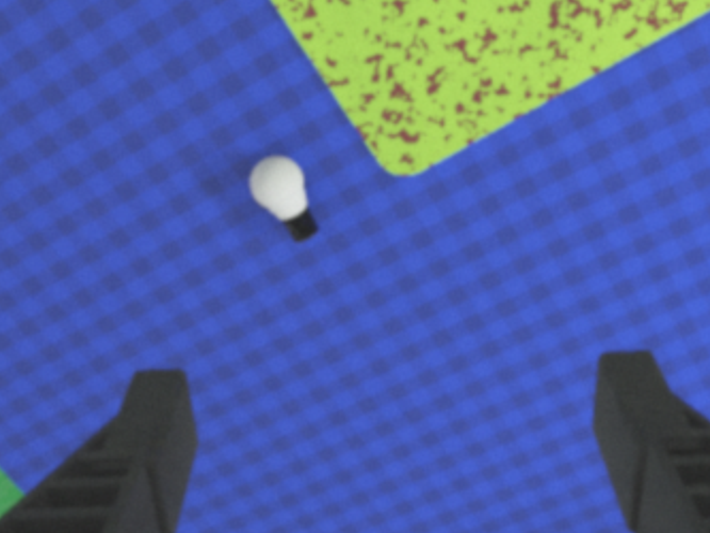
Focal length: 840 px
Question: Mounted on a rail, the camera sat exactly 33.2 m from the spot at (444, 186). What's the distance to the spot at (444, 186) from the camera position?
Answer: 33.2 m can't be right. It looks like about 33.2 centimetres.

